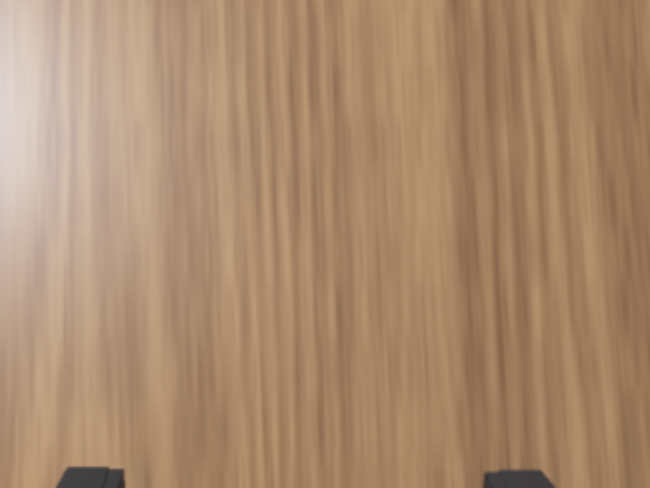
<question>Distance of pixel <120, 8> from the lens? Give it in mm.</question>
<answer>Close to 263 millimetres.</answer>
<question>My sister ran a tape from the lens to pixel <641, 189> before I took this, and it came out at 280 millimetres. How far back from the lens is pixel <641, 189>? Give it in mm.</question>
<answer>280 millimetres.</answer>
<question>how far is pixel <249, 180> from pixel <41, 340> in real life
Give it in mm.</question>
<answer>I get 91 millimetres.</answer>
